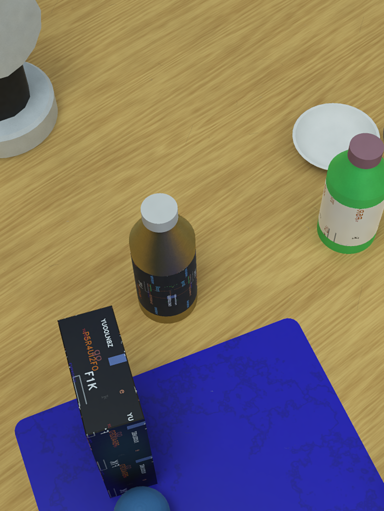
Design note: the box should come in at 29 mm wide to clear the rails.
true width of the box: 41 mm
